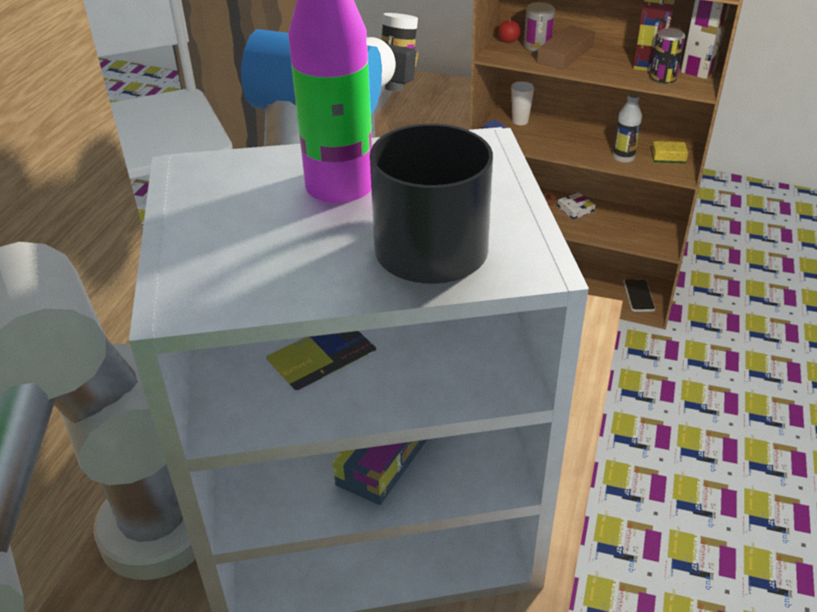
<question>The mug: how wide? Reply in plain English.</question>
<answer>The true width of the mug is 8.7 centimeters.</answer>
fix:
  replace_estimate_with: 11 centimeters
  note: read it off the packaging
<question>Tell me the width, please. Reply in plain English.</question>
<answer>The physical width of the mug comes out to 11 centimeters.</answer>
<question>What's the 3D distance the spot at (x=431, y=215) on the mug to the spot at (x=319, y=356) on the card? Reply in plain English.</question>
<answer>The straight-line distance between the spot at (x=431, y=215) on the mug and the spot at (x=319, y=356) on the card is 28.4 centimeters.</answer>
